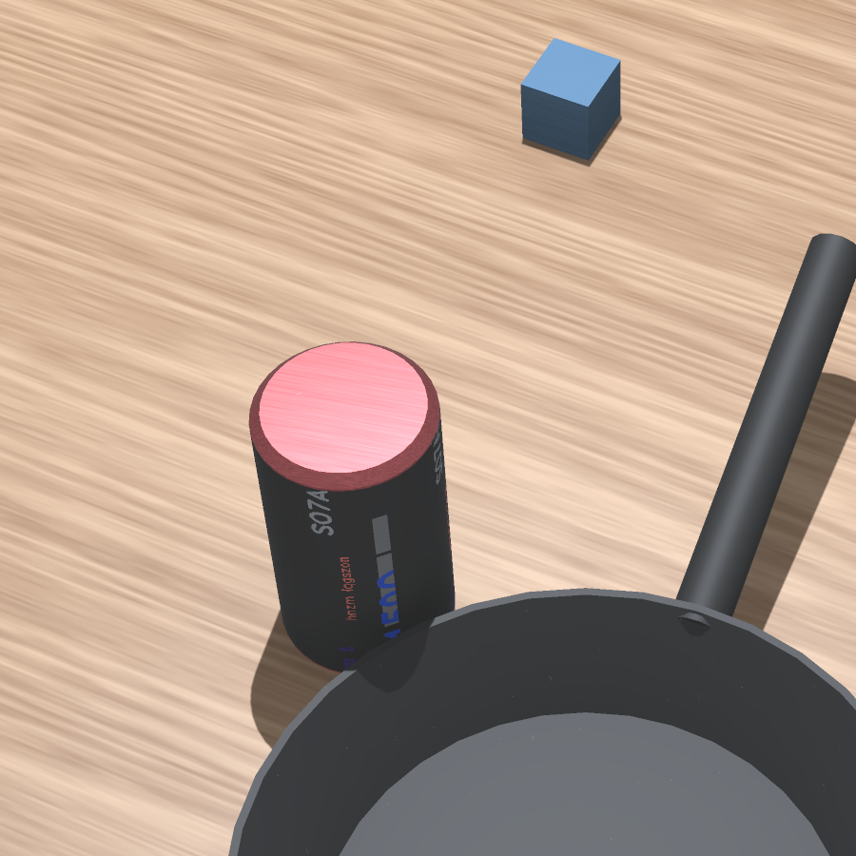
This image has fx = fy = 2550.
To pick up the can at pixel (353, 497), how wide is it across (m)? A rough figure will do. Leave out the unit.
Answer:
0.06
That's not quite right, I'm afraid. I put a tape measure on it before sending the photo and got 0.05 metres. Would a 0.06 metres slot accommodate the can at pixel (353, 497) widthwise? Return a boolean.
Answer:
true
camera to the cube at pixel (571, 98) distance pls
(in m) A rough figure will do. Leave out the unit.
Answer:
0.86
